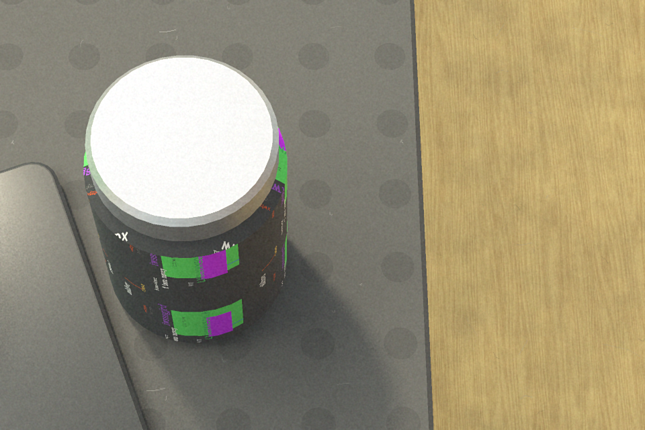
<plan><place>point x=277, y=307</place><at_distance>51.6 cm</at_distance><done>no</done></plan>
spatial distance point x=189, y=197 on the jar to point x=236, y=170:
1.7 cm
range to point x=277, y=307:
57.1 cm
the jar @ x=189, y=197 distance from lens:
47.4 cm
